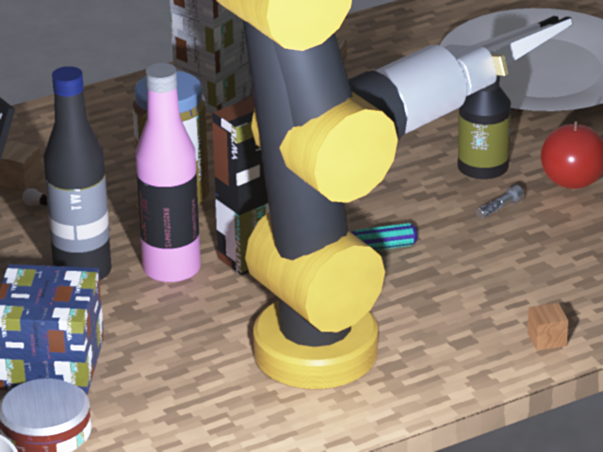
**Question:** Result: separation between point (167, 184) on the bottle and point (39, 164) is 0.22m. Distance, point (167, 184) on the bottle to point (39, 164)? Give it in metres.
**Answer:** 0.22m

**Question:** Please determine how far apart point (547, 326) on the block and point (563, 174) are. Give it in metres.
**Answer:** 0.22m

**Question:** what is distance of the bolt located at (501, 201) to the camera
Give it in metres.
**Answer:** 2.05m

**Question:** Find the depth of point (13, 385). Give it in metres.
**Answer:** 1.86m

